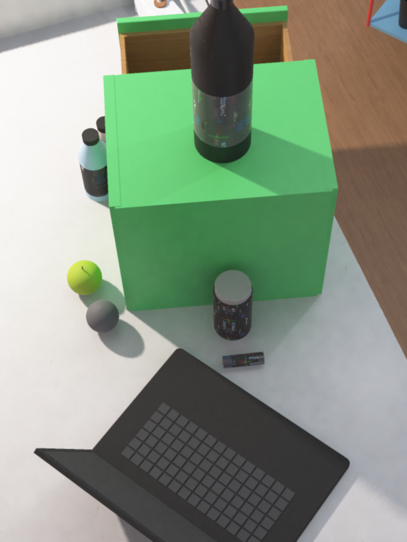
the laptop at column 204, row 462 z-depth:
5.6ft.
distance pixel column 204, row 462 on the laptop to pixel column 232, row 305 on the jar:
0.8ft.
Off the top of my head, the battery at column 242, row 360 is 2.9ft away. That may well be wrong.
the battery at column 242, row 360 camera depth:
5.8ft.
